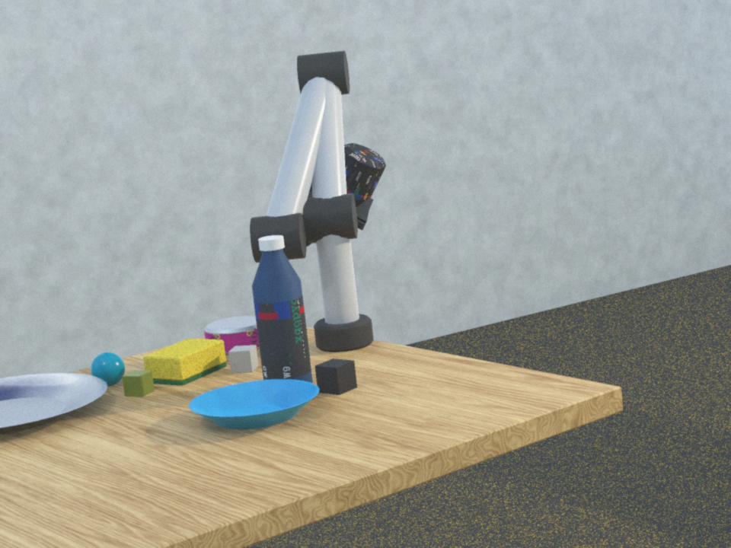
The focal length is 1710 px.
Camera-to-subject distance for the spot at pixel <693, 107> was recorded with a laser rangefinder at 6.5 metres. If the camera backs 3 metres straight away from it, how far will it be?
9.5 metres
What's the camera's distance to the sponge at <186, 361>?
~2.36 metres
